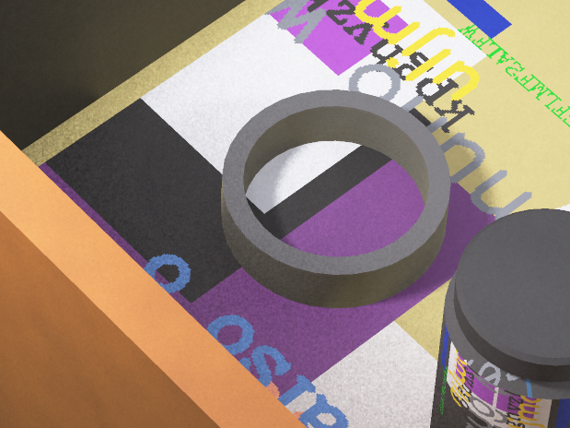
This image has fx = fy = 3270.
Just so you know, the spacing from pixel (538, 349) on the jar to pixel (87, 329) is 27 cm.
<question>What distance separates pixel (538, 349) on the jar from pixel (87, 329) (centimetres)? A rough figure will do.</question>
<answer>27</answer>
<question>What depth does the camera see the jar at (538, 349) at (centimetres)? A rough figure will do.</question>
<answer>155</answer>
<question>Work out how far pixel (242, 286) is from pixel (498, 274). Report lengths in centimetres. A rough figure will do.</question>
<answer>22</answer>
